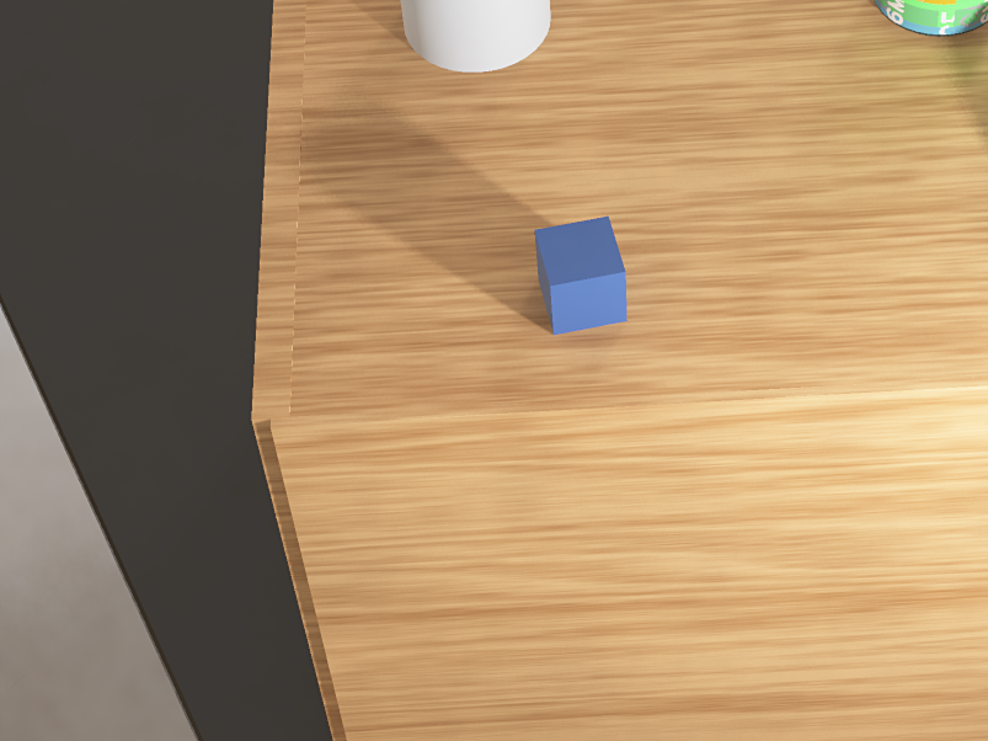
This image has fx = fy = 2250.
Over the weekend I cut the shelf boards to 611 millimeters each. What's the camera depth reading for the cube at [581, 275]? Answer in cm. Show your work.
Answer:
True size ~ 3.0 cm
Opposite edges: (540, 283), (624, 267)
Size in the image = sqrt((624 - 540)**2 + (283 - 267)**2) = 86 px
Depth = focal length * true size / size in the image = 2250 * 3.0 / 86 = 78.5 cm
